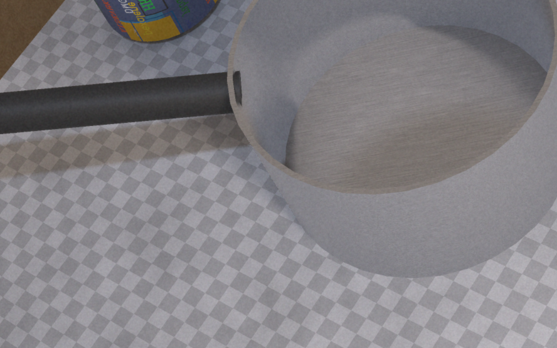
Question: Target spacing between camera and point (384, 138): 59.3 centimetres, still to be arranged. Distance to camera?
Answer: 74.9 centimetres

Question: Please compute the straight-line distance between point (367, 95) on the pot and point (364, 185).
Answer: 6 centimetres

